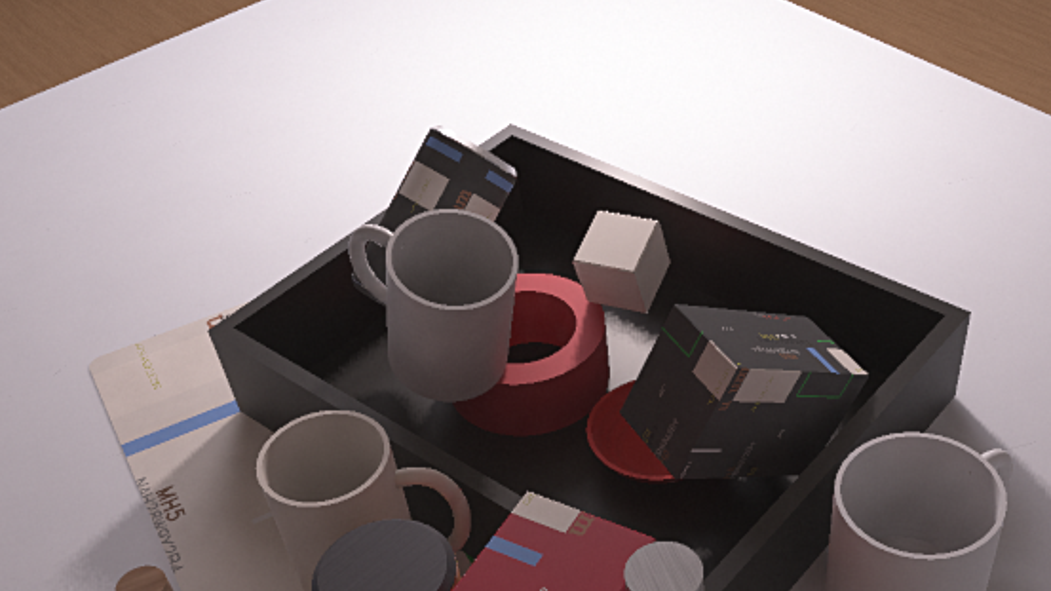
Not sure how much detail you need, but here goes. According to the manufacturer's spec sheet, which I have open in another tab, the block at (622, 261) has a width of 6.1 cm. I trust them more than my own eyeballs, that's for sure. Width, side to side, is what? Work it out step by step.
Real span: about 6.1 cm (given)
No estimate is needed, so the answer is 6.1 cm.
